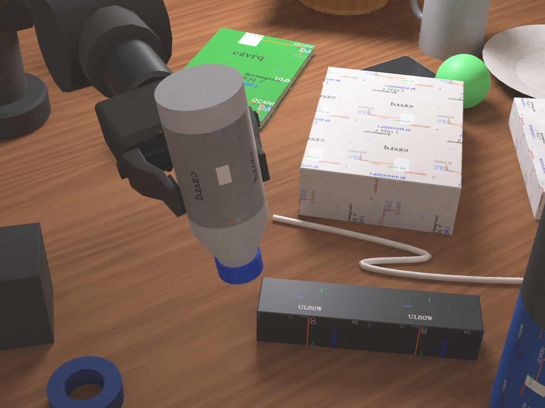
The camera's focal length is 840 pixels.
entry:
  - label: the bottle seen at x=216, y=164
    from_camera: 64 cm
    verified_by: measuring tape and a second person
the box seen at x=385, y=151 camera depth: 118.4 cm
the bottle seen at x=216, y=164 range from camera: 64 cm
